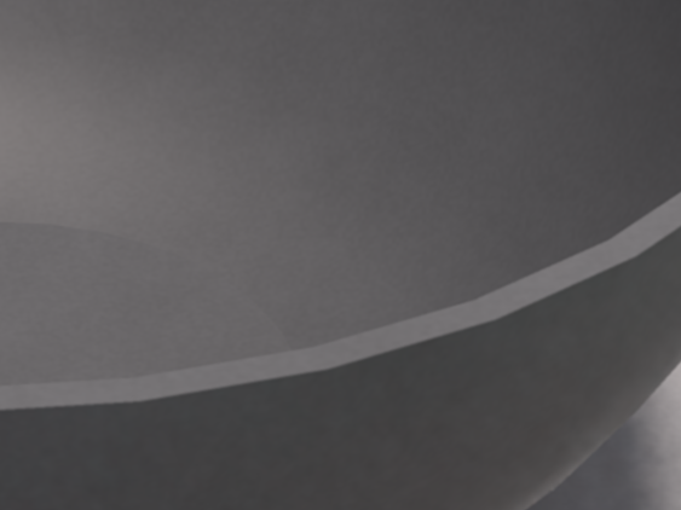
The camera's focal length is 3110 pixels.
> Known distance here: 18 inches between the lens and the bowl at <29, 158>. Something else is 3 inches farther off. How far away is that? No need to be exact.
21 inches.
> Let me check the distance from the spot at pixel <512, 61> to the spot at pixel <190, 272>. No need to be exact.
Approximately 2 inches.
